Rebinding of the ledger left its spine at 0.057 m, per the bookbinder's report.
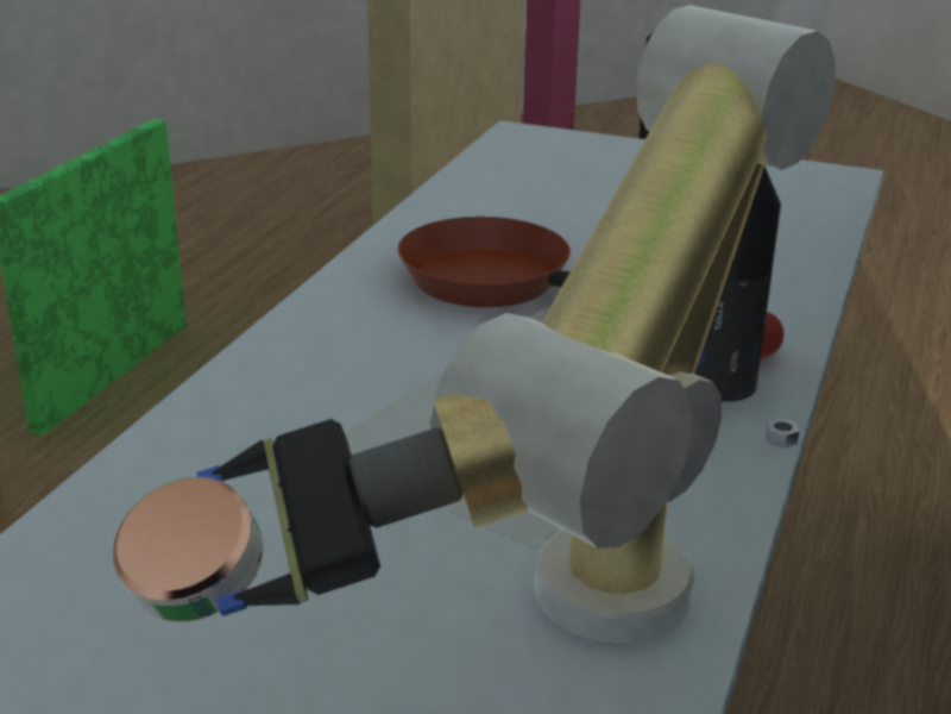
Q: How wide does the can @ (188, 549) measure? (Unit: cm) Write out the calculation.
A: Depth: about 76.4 cm
Edges: (131, 592), (247, 504)
Size in pixels = sqrt((247 - 131)^2 + (592 - 504)^2) = 146 px
Focal length: about 1290 px
Real size = depth * size in pixels / focal length = 76.4 * 146 / 1290 = 8.6 cm
